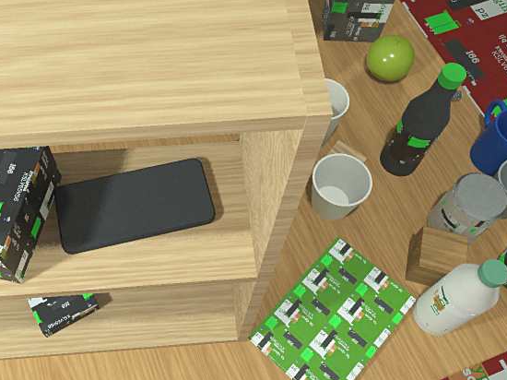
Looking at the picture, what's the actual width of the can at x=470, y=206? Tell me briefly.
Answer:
roughly 9.6 centimeters
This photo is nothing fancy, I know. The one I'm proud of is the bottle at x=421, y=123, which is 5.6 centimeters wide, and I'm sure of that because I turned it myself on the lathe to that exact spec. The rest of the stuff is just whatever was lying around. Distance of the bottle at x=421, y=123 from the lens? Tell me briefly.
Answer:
That's 81 centimeters.
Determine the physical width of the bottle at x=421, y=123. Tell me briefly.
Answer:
That's given as 5.6 centimeters.
